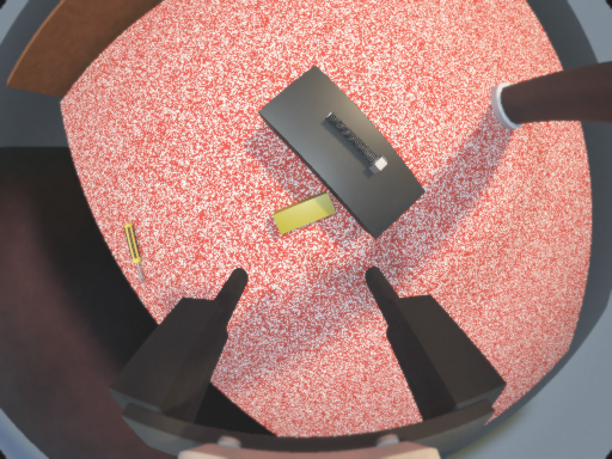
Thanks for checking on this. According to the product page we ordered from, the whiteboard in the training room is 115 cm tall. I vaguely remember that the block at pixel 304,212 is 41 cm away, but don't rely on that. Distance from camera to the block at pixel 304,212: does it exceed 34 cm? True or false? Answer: false
